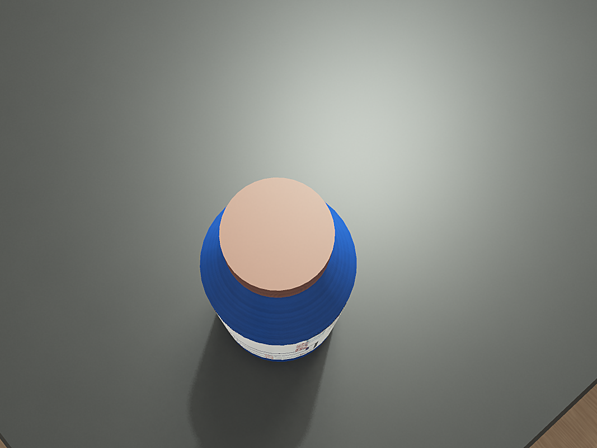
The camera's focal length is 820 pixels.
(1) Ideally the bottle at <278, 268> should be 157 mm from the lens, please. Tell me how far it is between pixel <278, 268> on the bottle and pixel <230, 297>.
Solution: 32 mm
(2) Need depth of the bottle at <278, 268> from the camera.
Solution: 210 mm
